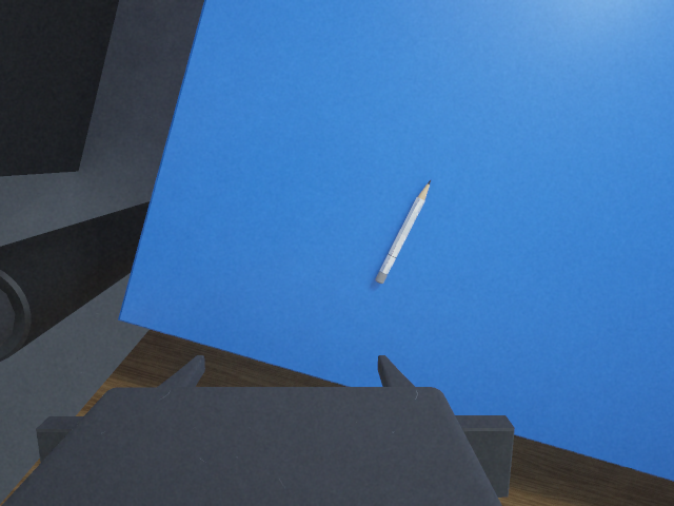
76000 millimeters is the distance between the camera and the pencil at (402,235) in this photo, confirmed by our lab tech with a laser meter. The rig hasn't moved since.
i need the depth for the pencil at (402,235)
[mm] I think there's been a mix-up: it looks like 388 millimeters, not 76000 millimeters.
